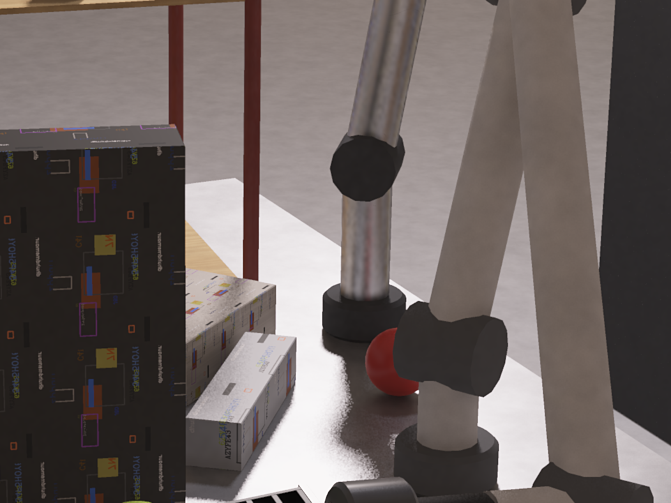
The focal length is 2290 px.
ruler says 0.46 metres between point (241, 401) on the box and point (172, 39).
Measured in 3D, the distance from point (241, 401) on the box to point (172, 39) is 0.46 metres.
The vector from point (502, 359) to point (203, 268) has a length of 0.4 metres.
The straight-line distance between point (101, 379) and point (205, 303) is 0.25 metres.
